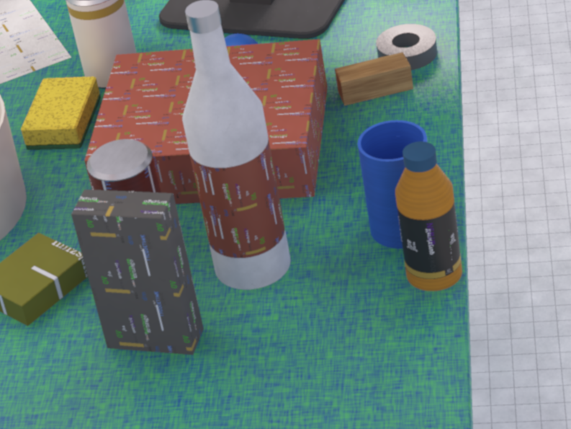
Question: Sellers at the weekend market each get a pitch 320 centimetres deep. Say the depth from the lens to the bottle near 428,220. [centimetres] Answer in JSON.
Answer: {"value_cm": 159}

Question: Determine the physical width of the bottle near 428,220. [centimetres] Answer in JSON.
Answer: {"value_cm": 5}

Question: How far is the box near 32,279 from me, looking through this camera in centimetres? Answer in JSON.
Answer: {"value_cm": 173}

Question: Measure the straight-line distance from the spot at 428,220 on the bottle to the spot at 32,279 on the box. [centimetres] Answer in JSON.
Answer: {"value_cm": 40}

